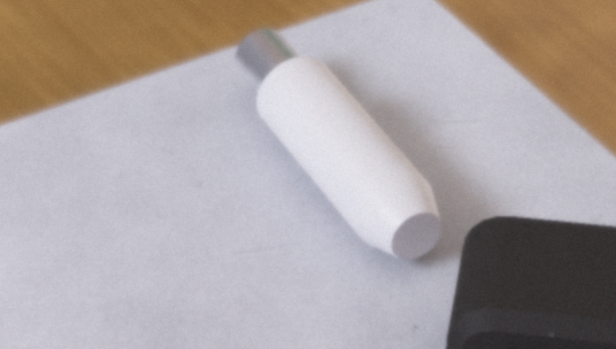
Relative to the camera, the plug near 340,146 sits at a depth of 44.1 cm.
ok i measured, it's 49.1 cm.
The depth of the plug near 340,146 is 49.1 cm.
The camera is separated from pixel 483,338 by 44.9 cm.
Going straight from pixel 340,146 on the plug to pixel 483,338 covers 5.6 cm.
